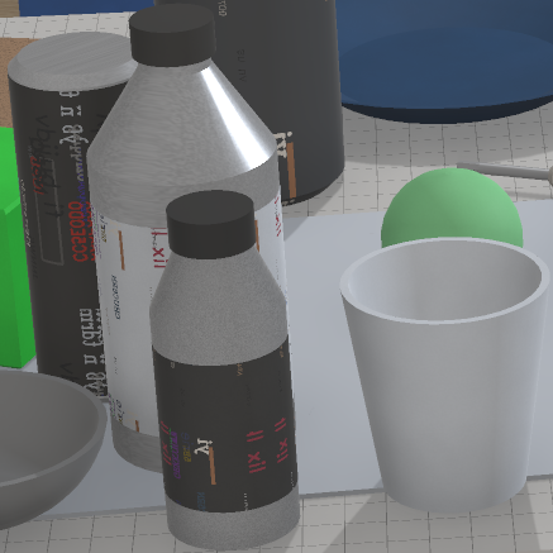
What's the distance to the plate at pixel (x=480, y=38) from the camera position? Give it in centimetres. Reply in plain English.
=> Somewhere near 170 centimeters.
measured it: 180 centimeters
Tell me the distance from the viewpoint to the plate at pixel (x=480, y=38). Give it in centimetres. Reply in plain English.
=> That's given as 180 centimeters.
